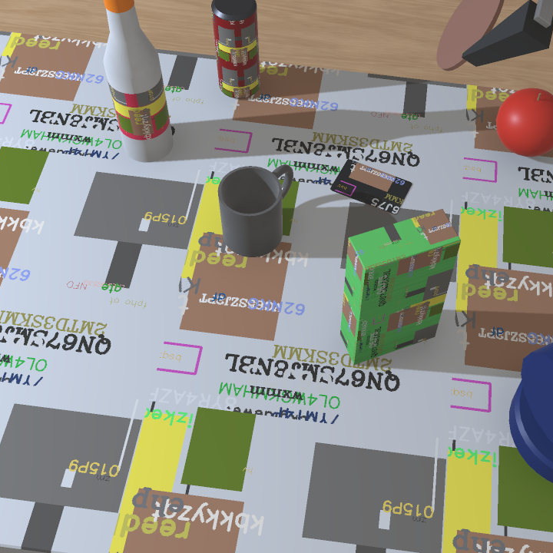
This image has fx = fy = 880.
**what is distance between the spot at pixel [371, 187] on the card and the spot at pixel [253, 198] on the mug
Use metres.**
0.145

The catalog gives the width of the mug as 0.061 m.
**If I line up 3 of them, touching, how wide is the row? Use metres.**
0.183

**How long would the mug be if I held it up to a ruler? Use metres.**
0.092

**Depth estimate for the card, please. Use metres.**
0.969

